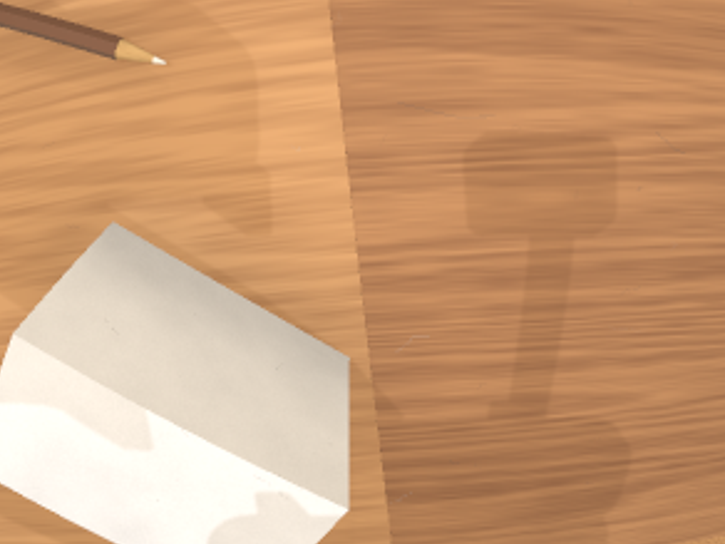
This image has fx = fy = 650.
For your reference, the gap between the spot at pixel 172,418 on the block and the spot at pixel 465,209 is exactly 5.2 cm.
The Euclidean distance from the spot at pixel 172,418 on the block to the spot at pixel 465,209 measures 5.2 cm.
